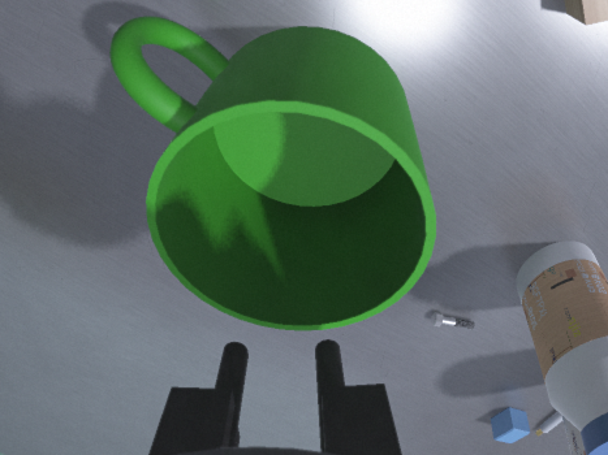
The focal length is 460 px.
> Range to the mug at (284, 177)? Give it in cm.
Roughly 21.1 cm.
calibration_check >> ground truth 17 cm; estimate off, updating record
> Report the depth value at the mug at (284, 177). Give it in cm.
That's 17 cm.
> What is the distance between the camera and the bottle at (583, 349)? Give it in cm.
14.1 cm.
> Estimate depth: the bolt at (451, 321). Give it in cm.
21.2 cm from the camera.
